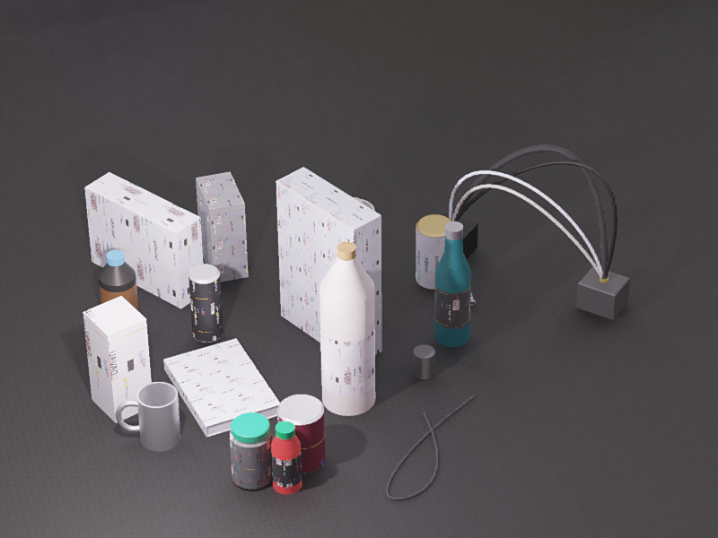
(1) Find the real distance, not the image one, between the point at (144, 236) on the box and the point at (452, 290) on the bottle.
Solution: 55 centimeters
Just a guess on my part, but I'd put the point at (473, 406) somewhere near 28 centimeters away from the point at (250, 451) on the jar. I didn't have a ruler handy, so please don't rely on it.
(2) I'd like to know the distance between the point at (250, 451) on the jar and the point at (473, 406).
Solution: 42 centimeters
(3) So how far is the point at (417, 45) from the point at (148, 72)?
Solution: 55 centimeters
